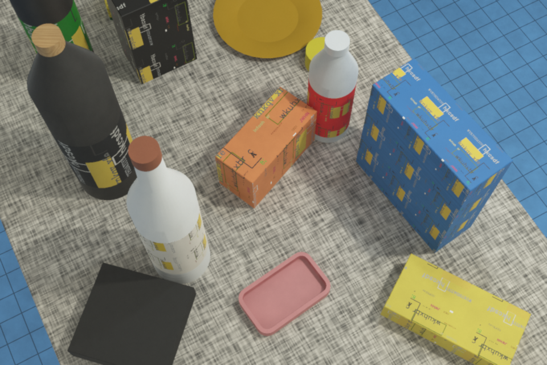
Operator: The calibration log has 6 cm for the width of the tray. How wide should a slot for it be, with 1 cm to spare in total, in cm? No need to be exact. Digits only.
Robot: 7
